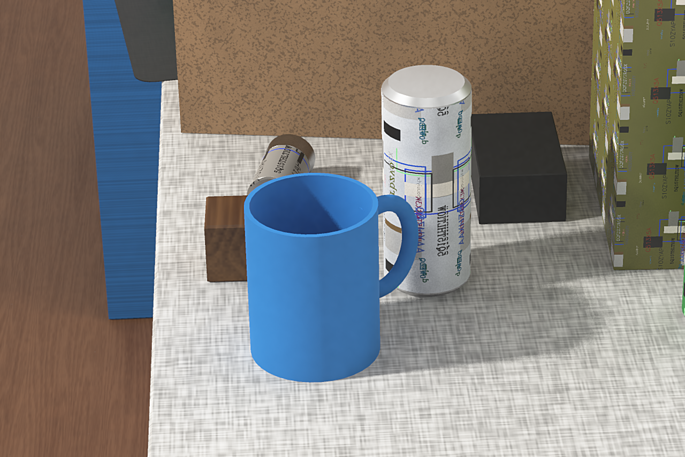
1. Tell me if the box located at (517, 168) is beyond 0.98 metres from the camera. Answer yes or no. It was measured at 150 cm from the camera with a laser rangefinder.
Yes.
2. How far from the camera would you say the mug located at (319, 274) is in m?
1.32
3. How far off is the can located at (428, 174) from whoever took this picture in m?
1.39
